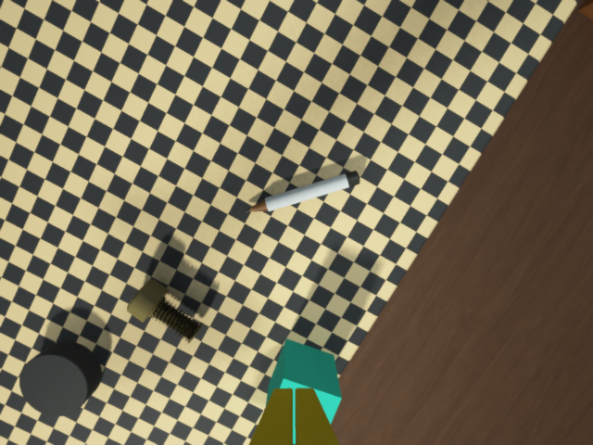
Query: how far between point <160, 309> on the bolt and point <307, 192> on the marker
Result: 14.8 cm.
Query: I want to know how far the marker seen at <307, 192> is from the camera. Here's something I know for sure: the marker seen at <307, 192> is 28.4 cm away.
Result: 28.4 cm.
